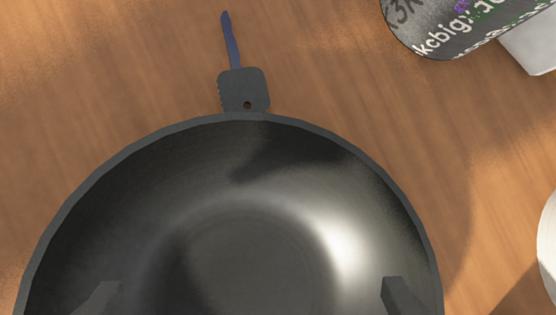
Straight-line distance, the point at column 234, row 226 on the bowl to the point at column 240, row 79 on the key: 0.069 meters.
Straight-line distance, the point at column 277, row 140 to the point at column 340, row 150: 0.025 meters.
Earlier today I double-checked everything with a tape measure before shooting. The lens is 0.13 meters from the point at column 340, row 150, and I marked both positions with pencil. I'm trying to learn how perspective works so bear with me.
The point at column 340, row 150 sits 0.13 meters from the camera.
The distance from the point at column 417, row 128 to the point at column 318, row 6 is 0.083 meters.
